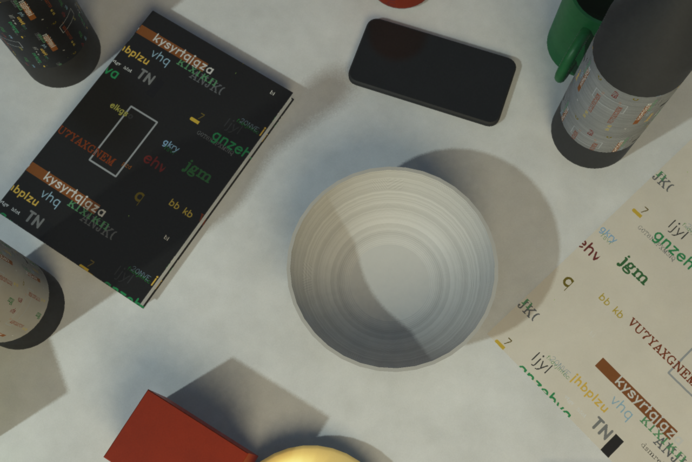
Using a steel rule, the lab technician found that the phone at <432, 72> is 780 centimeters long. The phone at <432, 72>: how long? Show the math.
780 centimeters can't be right, so I'll go by the picture.
Depth ≈ 80.5 cm
Endpoints: (358, 48), (507, 95)
Span in pixels = √((507 - 358)² + (95 - 48)²) = 156 px
Focal length ≈ 840 px
Physical span = depth × span in pixels / focal length = 80.5 × 156 / 840 = 14.9 cm
